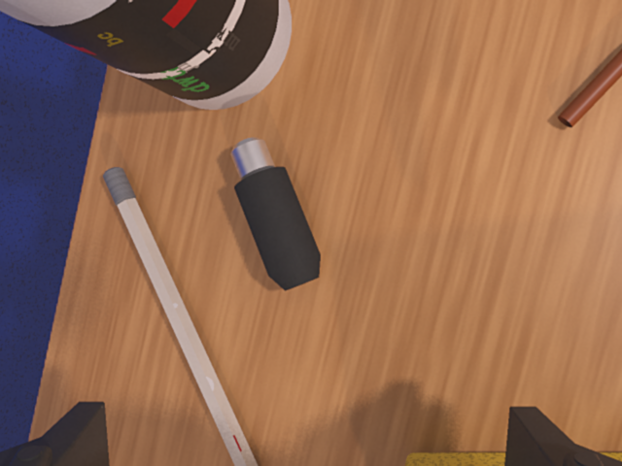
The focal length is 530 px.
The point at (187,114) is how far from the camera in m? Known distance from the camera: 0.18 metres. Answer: 0.18 metres.
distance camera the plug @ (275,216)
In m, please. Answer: 0.154 metres.
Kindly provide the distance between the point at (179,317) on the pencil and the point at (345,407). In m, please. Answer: 0.061 metres.
